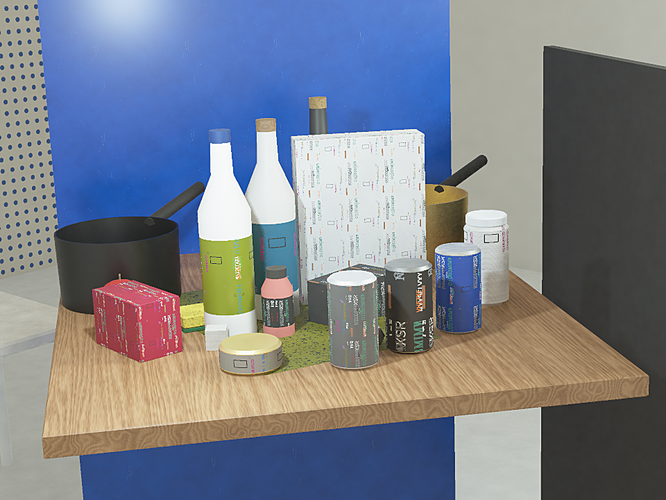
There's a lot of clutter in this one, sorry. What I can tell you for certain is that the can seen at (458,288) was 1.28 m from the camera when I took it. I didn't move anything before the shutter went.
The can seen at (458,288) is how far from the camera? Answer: The camera is 1.28 m from the can seen at (458,288).
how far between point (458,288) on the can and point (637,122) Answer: It comes to 0.34 m.
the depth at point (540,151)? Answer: That's 3.47 m.
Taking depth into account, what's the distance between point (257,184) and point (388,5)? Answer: I get 0.51 m.
